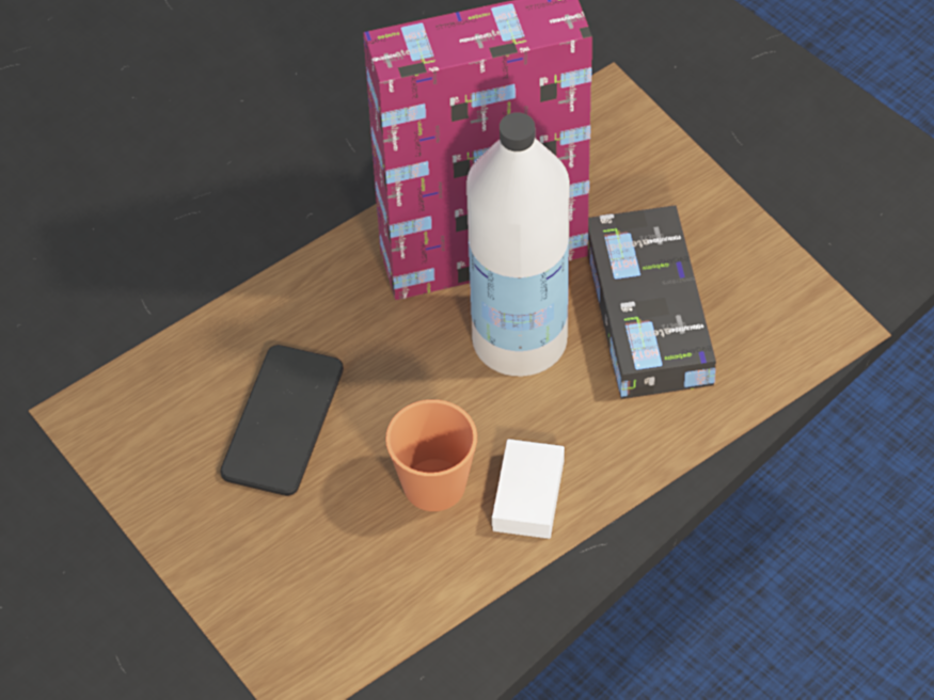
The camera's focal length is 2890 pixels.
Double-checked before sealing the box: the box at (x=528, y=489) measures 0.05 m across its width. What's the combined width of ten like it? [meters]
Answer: It works out to 0.5 m.
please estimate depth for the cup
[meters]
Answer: The camera is 2.53 m from the cup.
